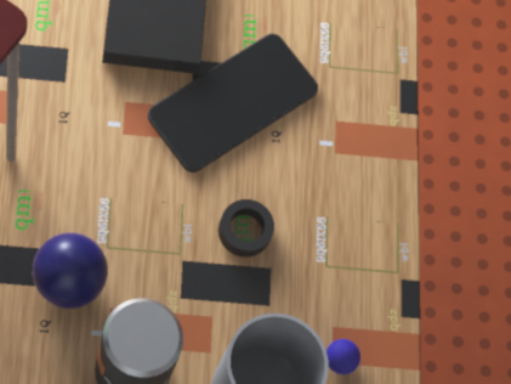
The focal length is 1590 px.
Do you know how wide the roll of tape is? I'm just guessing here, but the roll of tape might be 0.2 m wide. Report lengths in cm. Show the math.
Depth ≈ 144.7 cm
Edges: (222, 216), (269, 240)
Span in pixels = √((269 - 222)² + (240 - 216)²) = 53 px
Physical span = depth × span in pixels / focal length = 144.7 × 53 / 1590 = 4.8 cm
